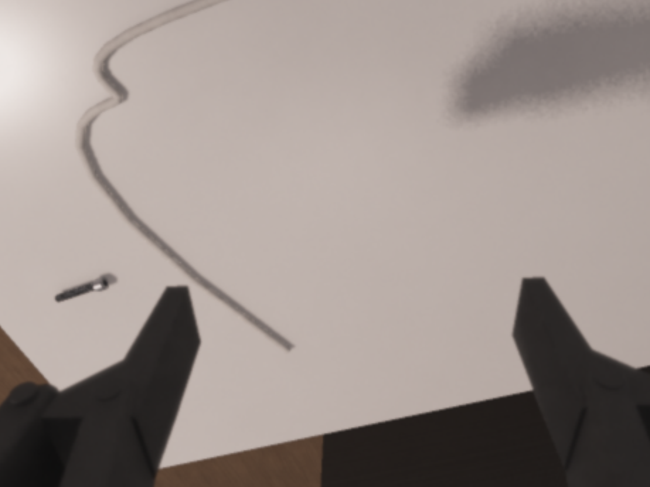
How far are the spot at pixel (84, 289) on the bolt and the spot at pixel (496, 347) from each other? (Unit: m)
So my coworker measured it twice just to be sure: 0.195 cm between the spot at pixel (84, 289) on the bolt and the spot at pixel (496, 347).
0.195 cm can't be right. It looks like about 0.195 m.
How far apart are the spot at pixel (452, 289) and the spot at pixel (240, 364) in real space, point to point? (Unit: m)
Around 0.113 m
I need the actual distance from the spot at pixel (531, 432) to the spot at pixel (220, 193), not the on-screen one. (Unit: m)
Around 0.567 m
